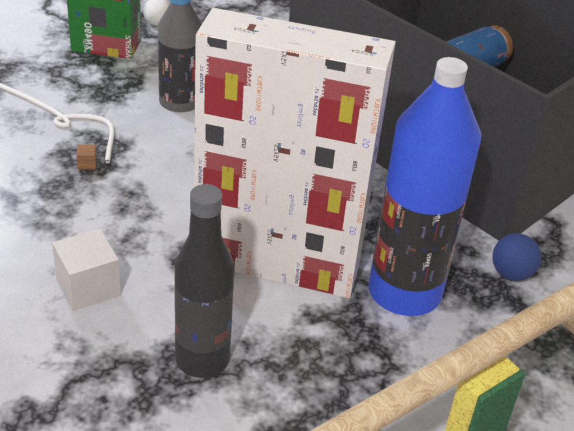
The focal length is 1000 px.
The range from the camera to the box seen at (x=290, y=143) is 104.9 cm.
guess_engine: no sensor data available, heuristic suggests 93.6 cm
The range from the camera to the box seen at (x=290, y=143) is 104.9 cm.
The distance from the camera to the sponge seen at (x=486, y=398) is 87.3 cm.
